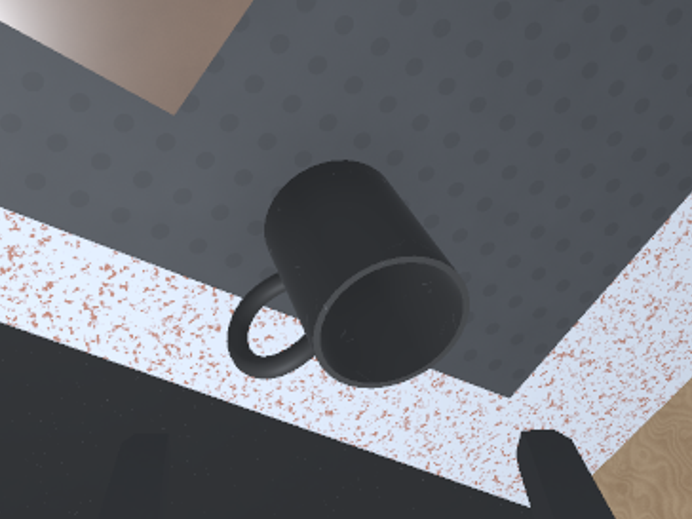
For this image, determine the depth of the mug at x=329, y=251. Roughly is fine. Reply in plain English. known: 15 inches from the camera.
It's 15 inches away.
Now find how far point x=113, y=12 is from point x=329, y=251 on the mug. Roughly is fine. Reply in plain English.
6 inches
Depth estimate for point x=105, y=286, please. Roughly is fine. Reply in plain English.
17 inches.
